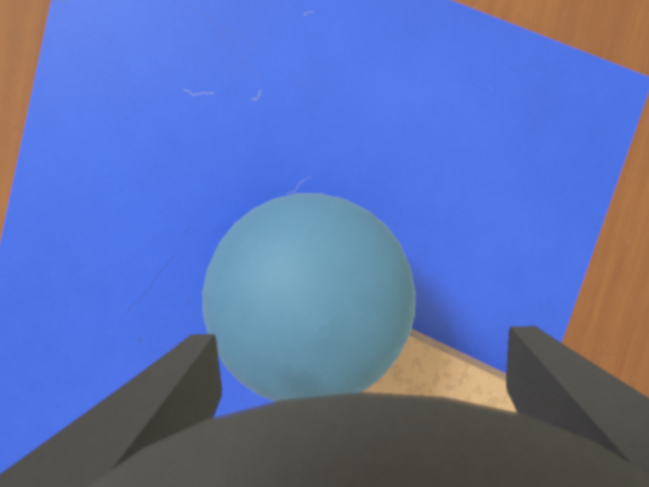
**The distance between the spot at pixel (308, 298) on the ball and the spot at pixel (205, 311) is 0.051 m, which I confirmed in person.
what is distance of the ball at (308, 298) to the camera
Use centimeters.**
17.3

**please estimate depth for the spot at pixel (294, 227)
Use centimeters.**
18.5

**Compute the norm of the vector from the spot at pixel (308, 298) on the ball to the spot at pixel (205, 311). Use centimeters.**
5.1

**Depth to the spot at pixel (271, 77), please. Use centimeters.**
24.8

